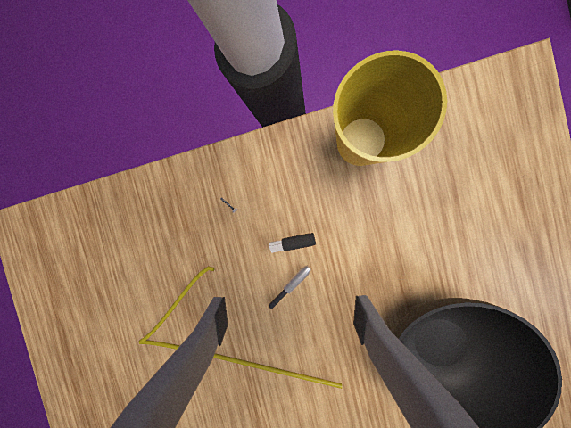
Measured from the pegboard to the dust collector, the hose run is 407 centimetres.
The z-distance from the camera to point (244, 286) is 27 centimetres.
